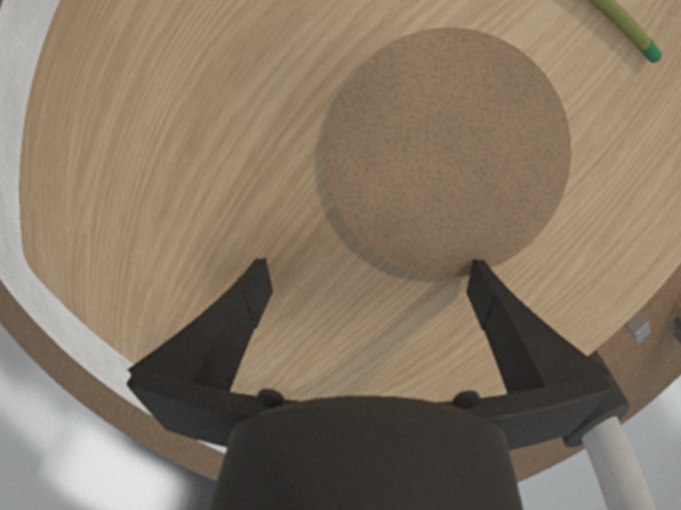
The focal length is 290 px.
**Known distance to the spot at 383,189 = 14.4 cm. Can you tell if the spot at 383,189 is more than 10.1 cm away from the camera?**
yep

